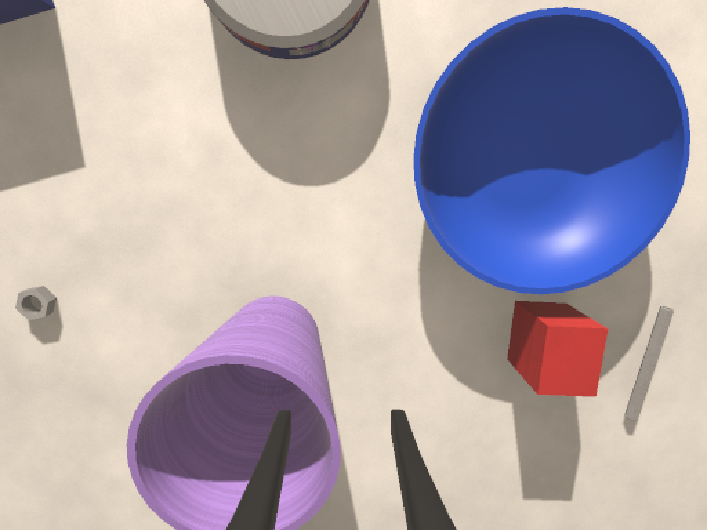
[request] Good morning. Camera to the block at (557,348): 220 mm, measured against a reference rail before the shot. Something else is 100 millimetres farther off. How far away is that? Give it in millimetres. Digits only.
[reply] 320
